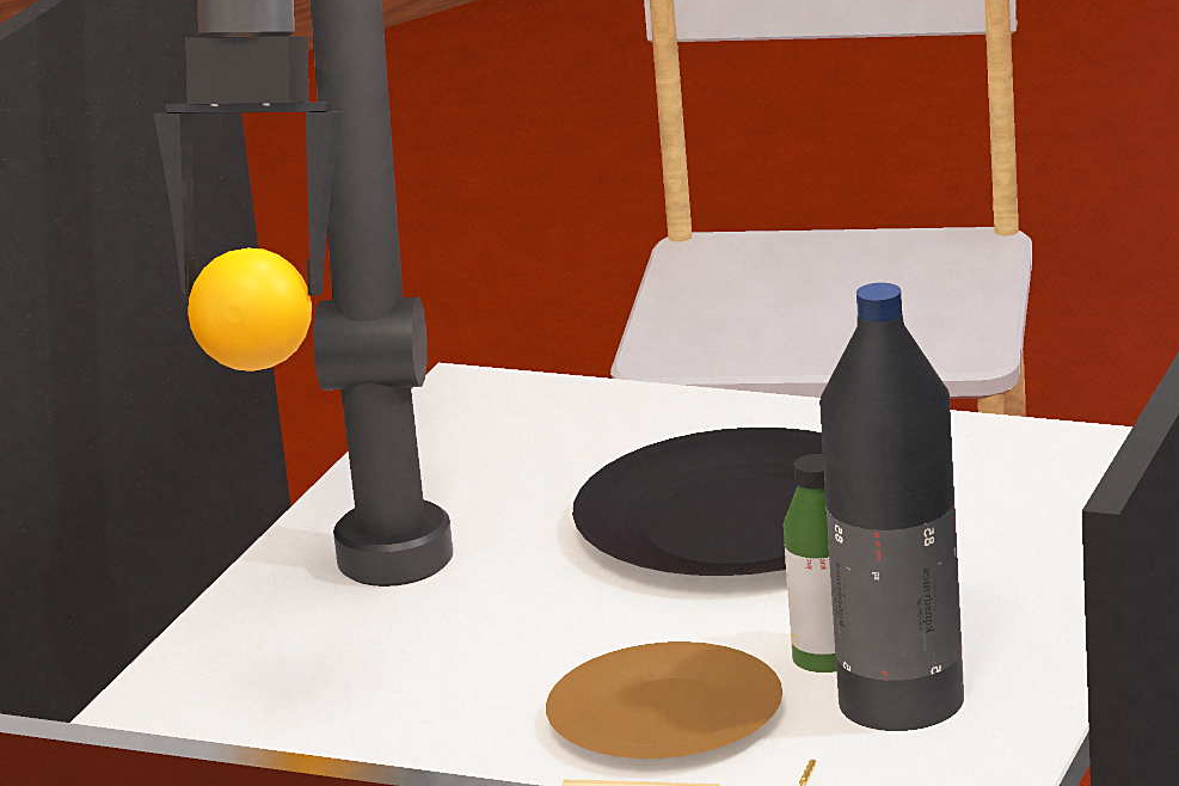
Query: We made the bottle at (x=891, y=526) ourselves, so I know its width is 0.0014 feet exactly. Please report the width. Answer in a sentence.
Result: It looks closer to 0.3 feet, so I'd double-check that 0.0014 feet.
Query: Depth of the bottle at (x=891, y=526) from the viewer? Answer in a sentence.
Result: The depth is 8.3 feet.
